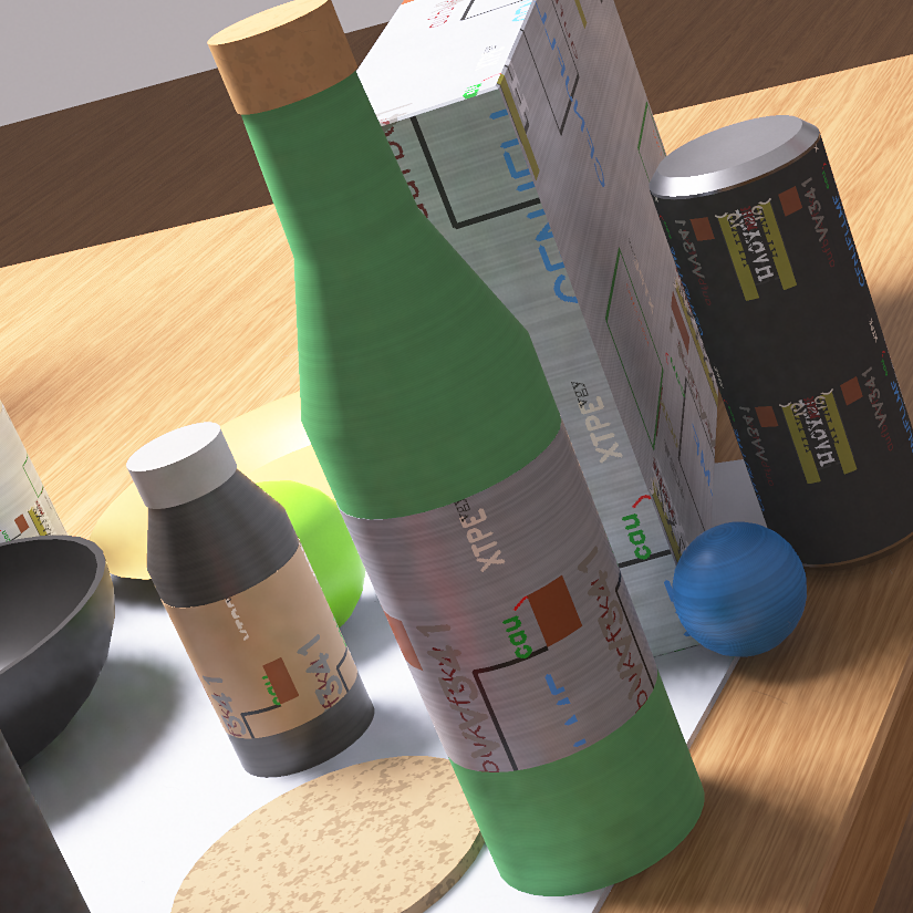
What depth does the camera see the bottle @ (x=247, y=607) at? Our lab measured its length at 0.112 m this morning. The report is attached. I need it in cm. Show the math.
Real span: about 11.2 cm (your figure)
Opposite edges: (166, 434), (321, 762)
Apparent span = sqrt((321 - 166)^2 + (762 - 434)^2) = 363 px
Focal length: about 2190 px
Distance = focal length * real span / apparent span = 2190 * 11.2 / 363 = 67.6 cm
